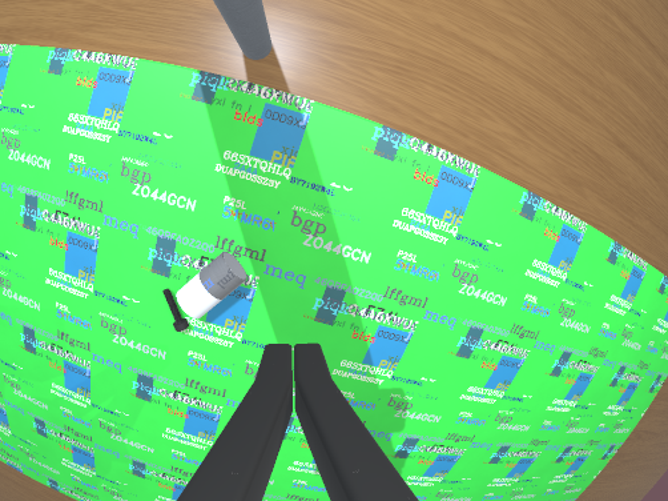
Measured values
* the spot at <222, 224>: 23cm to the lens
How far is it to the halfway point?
11.5cm

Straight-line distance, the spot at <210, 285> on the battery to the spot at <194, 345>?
~6.8cm

